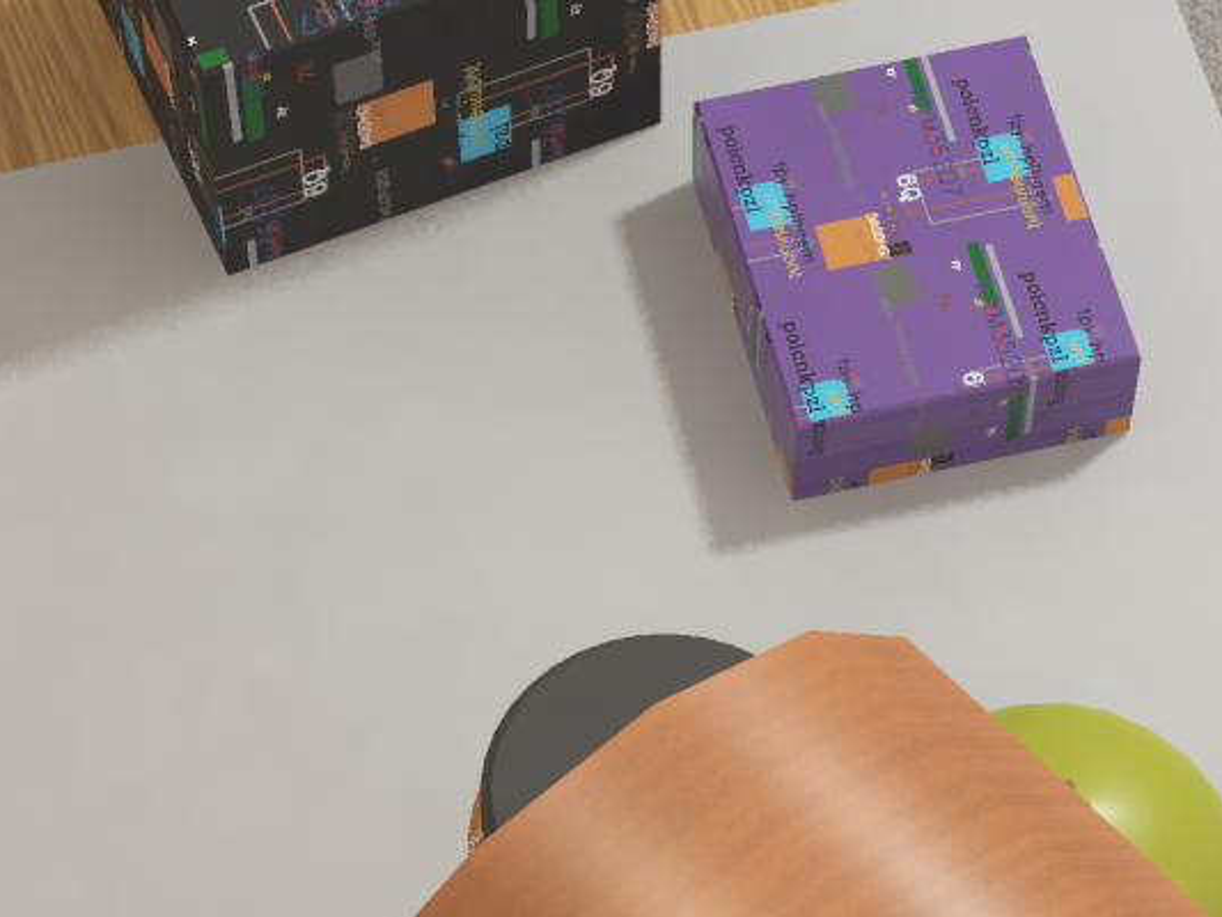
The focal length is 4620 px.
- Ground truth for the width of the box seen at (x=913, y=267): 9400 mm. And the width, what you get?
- About 75 mm, going by the photo. Is 9400 mm a typo?
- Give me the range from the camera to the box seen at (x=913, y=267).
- 939 mm
